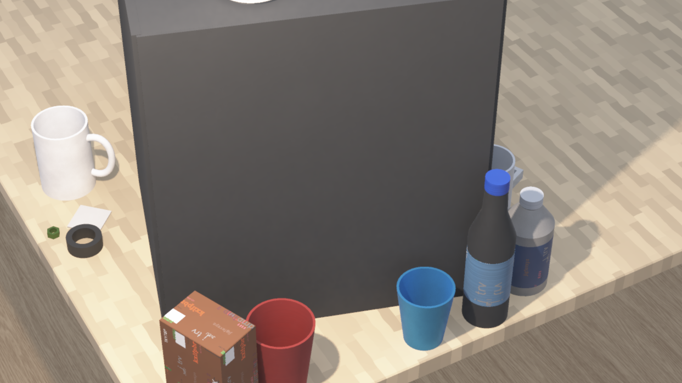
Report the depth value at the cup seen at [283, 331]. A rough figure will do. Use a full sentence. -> The z-distance from the camera to the cup seen at [283, 331] is 6 ft.
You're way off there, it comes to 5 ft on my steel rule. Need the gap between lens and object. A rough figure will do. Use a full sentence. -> Relative to the camera, the cup seen at [283, 331] sits at a depth of 5 ft.
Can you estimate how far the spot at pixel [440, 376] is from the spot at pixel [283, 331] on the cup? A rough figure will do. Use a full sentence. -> A straight line from the spot at pixel [283, 331] on the cup to the spot at pixel [440, 376] would be 3 ft long.
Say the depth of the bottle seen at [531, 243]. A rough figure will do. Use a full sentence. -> In camera coordinates, the bottle seen at [531, 243] has a depth of 5 ft.
